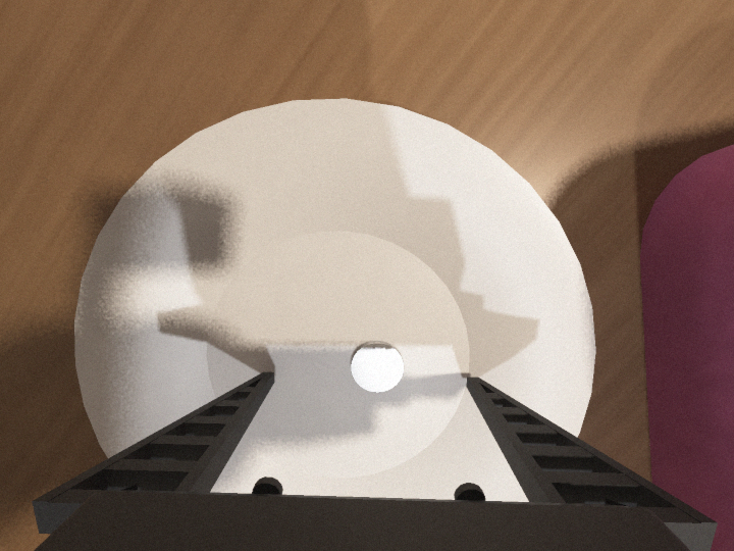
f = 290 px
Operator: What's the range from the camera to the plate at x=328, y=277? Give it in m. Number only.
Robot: 0.106
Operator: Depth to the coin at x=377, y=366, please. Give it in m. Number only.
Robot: 0.11
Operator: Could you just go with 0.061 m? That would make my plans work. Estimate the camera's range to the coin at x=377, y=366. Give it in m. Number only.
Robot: 0.11
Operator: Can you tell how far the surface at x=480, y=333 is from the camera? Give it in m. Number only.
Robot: 0.108
